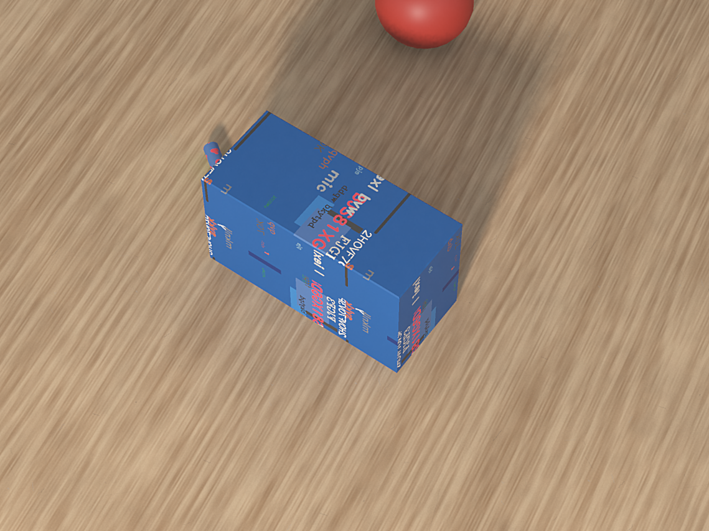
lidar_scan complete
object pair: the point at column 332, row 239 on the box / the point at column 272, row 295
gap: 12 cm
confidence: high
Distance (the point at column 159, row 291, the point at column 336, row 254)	19 cm.
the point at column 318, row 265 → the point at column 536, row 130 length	28 cm.
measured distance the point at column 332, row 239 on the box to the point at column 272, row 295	12 cm.
